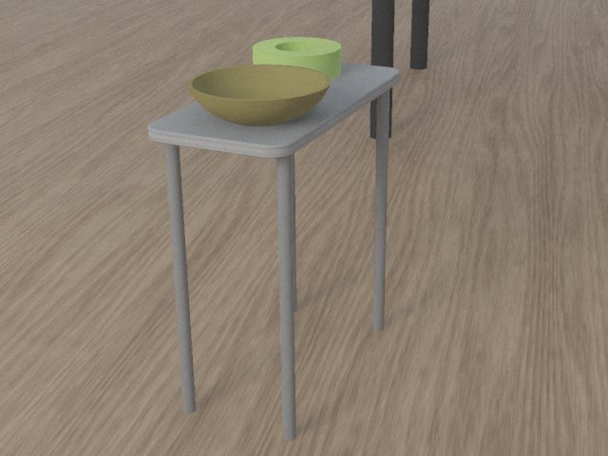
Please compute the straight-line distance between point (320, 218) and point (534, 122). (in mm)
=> 444
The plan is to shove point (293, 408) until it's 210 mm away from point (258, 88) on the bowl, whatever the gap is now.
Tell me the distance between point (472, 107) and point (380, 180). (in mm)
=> 684
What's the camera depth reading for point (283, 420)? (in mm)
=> 645
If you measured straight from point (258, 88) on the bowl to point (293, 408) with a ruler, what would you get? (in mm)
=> 211
